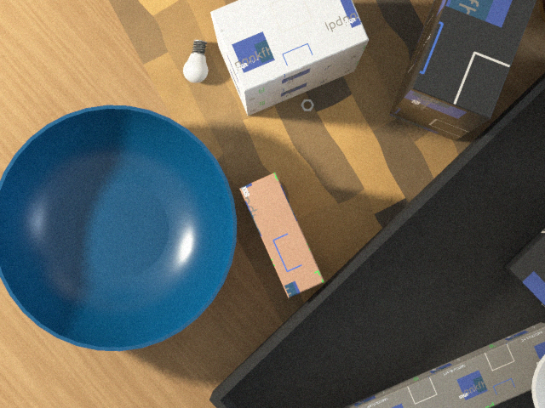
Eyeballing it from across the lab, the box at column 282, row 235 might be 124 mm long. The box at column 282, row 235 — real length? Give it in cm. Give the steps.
Distance from the camera ≈ 107.2 cm
Edge pixels: (257, 180), (306, 289)
Size in the image = sqrt((306 - 257)^2 + (289 - 180)^2) = 120 px
Focal length ≈ 1370 px
Physical size = distance from the camera * size in the image / focal length = 107.2 * 120 / 1370 = 9.4 cm
